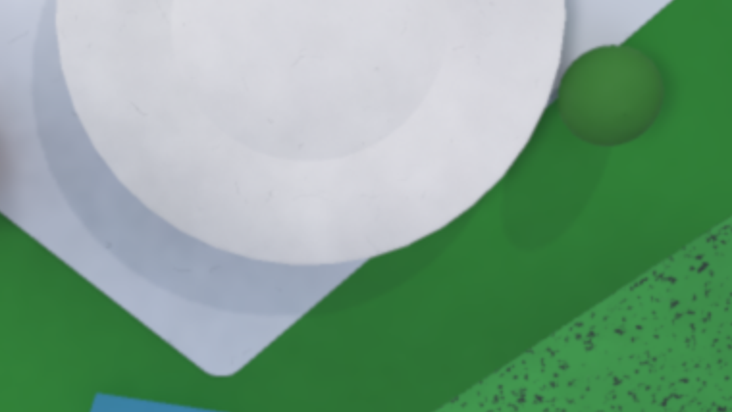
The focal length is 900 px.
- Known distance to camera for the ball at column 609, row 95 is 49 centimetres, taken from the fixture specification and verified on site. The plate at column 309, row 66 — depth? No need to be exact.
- That's 52 centimetres.
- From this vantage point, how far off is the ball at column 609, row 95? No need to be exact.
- No need to estimate: it's 49 centimetres.
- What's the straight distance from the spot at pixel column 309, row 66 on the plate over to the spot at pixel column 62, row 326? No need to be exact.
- I get 24 centimetres.
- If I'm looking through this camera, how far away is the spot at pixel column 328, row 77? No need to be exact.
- 52 centimetres.
